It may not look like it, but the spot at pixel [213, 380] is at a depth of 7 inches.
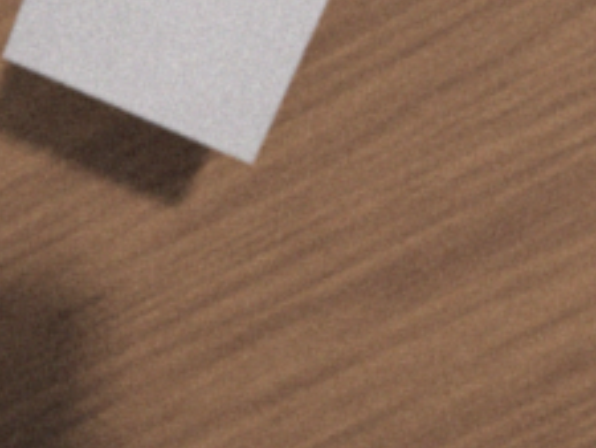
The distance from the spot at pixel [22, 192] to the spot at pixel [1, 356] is 1 inch.
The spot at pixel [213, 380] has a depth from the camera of 7 inches.
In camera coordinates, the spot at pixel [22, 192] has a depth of 7 inches.
